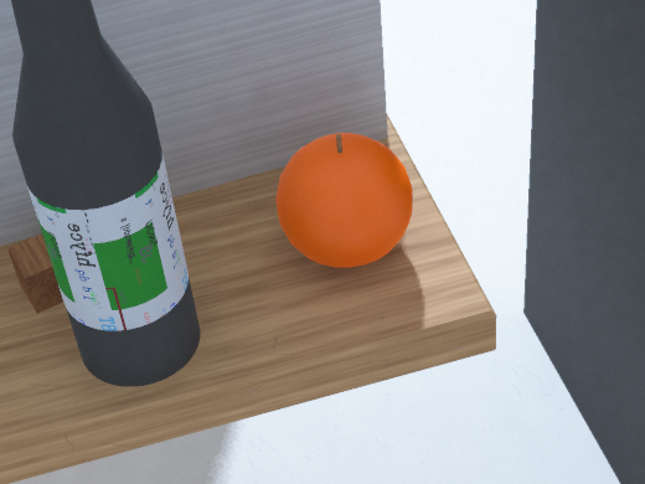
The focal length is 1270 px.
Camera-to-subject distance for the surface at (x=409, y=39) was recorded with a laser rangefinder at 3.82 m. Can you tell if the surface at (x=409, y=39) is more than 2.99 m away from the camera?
yes

